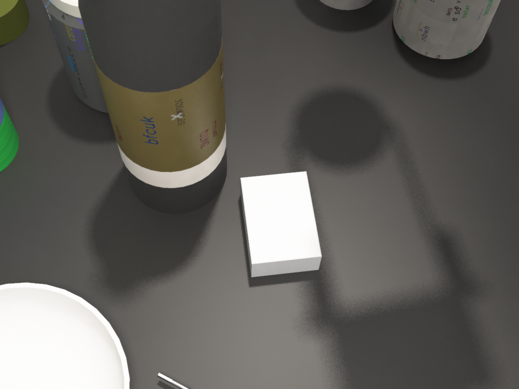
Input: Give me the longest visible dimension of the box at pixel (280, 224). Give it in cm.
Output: 7.1 centimeters
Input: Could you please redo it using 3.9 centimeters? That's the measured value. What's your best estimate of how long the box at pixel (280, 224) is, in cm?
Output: 3.9 centimeters
